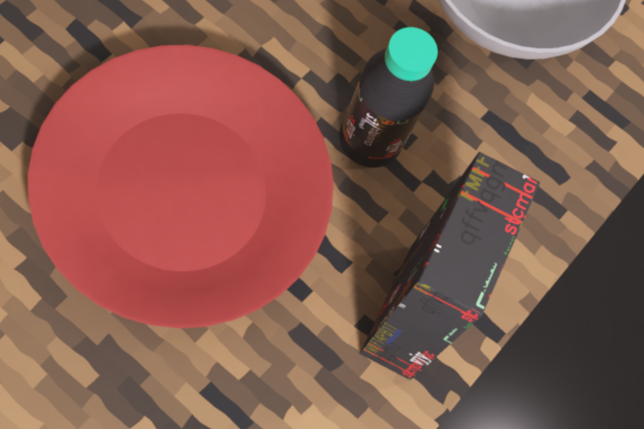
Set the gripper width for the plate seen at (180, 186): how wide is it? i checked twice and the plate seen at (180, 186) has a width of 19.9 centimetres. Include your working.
Physical size = 19.9 cm, as given
There's nothing to calculate: the width is 19.9 cm.
